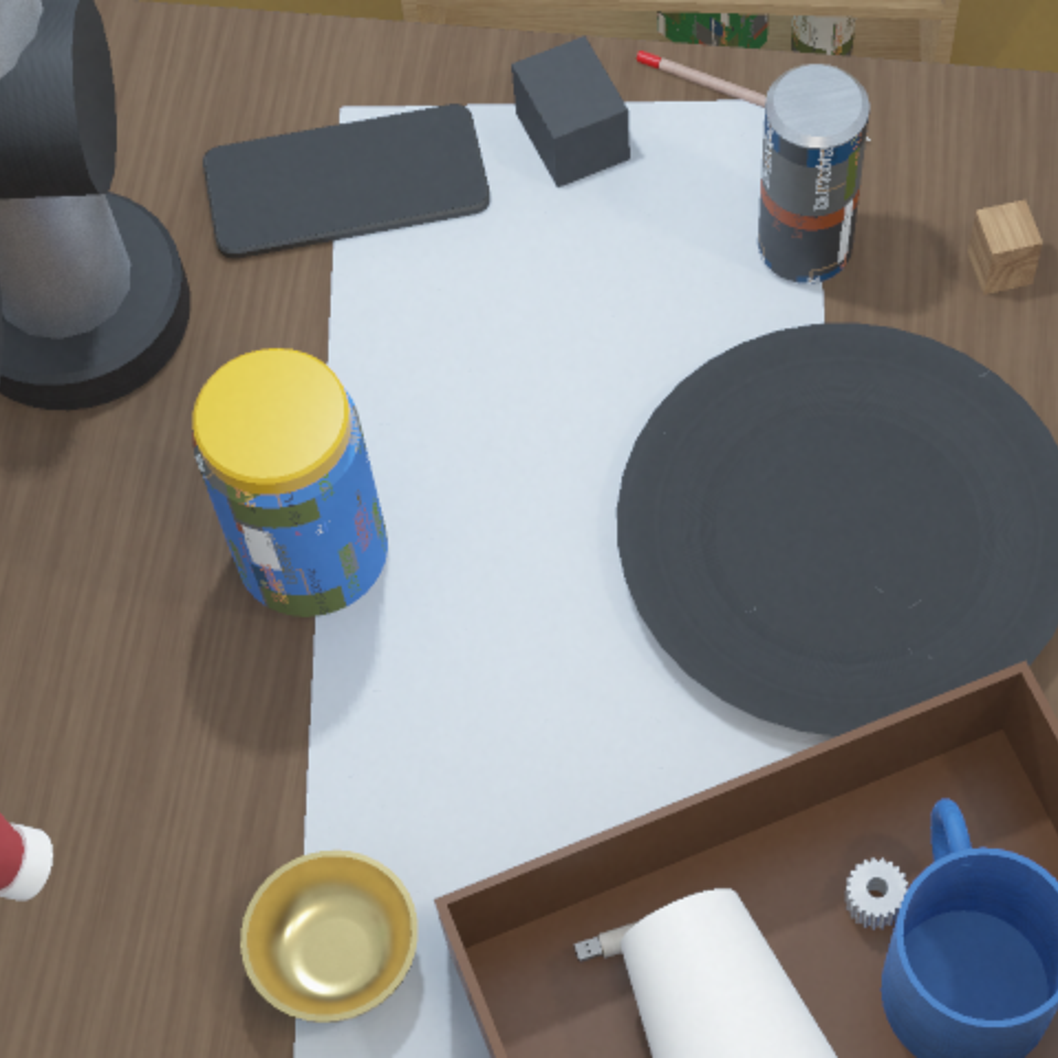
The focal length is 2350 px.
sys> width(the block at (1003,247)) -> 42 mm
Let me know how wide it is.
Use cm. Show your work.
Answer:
Actual size = 4.2 cm, as given
So the width is 4.2 cm.
